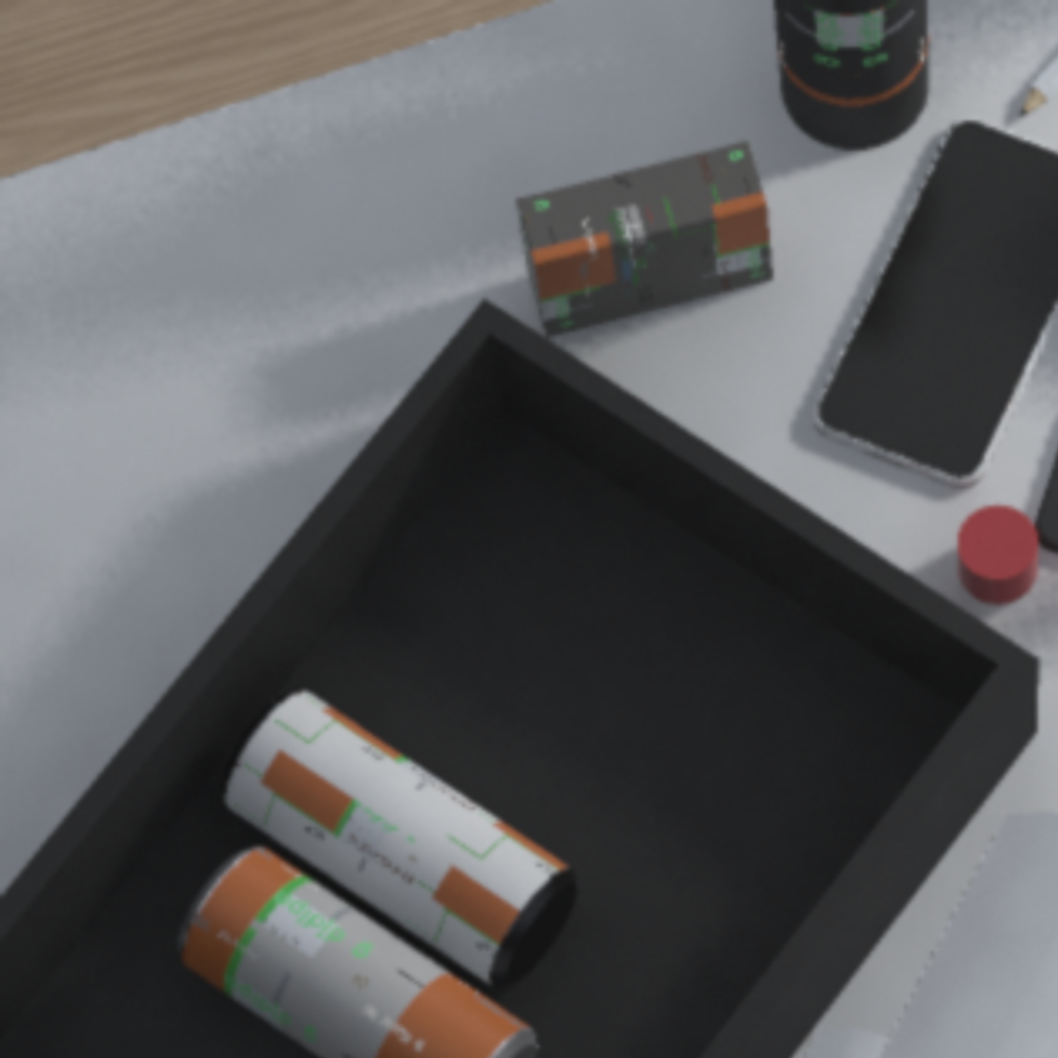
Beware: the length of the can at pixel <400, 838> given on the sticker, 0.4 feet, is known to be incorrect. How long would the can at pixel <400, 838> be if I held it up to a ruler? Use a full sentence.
The longest visible dimension of the can at pixel <400, 838> is 0.5 feet.
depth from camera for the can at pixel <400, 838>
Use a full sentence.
The camera sees the can at pixel <400, 838> at a depth of 8 feet.
